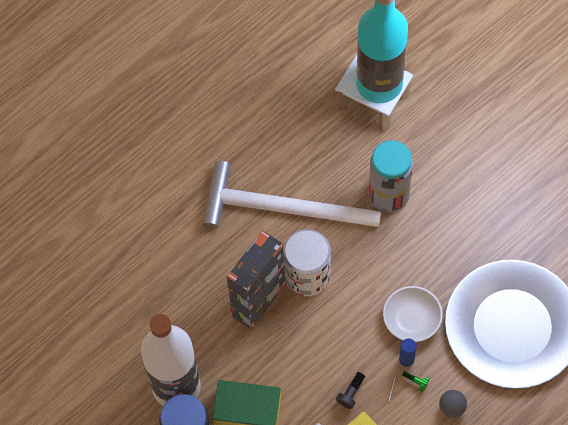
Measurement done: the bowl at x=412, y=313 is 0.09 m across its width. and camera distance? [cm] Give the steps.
Physical span ≈ 9.0 cm (your figure)
Endpoints: (384, 309), (442, 318)
Apparent span = √((442 − 384)² + (318 − 309)²) = 59 px
Focal length ≈ 1830 px
Distance = focal length × physical span ÷ apparent span = 1830 × 9.0 ÷ 59 = 279.2 cm
